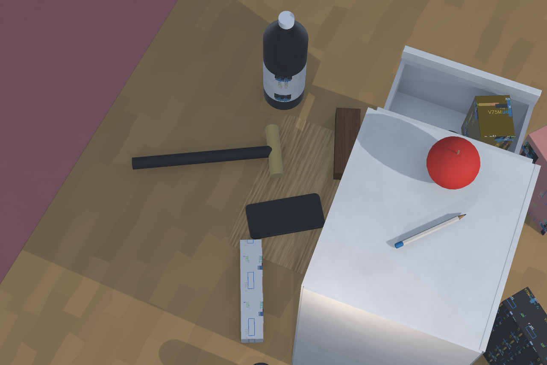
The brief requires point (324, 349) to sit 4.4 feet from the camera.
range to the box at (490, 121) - 5.4 feet
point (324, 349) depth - 5.5 feet
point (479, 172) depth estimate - 4.7 feet
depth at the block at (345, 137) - 6.7 feet
